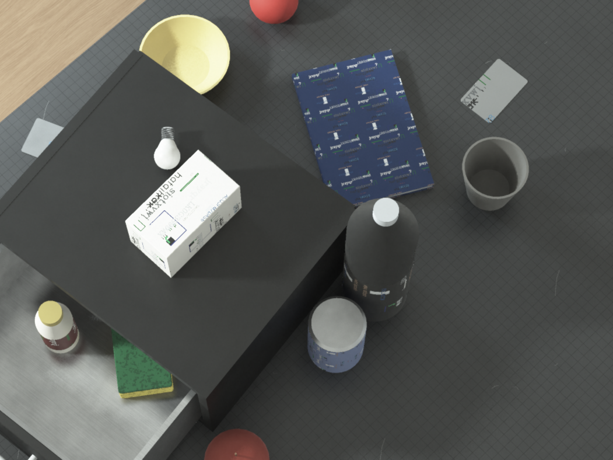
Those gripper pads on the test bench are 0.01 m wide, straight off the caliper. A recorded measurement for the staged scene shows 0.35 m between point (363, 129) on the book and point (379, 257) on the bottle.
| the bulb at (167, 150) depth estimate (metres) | 2.09 |
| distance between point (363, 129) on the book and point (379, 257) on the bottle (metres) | 0.35 |
